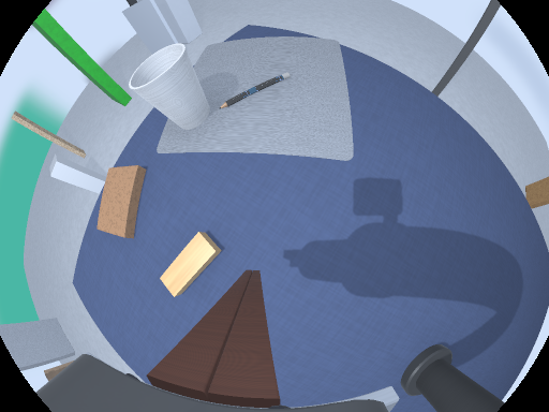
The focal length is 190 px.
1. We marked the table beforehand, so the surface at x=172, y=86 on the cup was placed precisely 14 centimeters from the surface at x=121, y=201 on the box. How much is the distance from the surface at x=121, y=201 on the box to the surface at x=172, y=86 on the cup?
14 centimeters.
